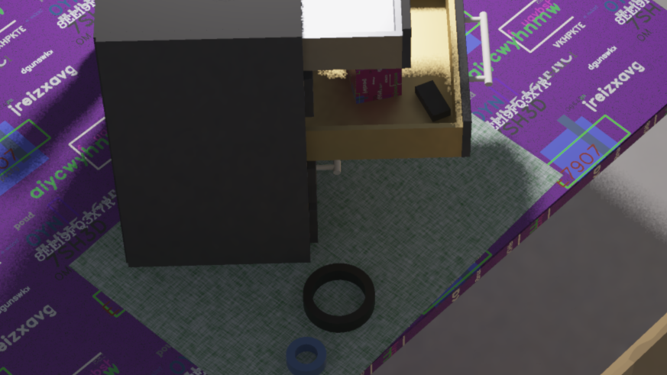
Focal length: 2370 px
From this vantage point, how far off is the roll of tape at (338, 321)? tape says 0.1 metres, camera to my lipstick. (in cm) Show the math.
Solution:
True size ≈ 10.1 cm
Edges: (303, 297), (374, 297)
Apparent size = 374 - 303 = 71 px
Depth = focal length · true size / apparent size = 2370 · 10.1 / 71 = 337.1 cm
